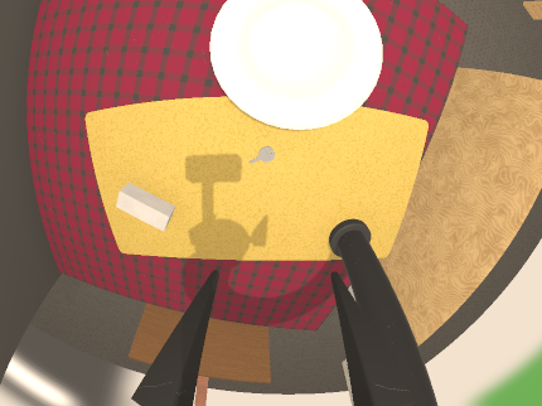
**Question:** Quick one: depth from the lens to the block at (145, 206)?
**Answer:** 38.5 centimetres.

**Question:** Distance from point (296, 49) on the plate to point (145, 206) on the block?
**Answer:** 36.2 centimetres.

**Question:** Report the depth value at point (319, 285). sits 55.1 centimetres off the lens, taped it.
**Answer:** 55.1 centimetres.

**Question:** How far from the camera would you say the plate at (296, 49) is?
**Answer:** 30.6 centimetres.

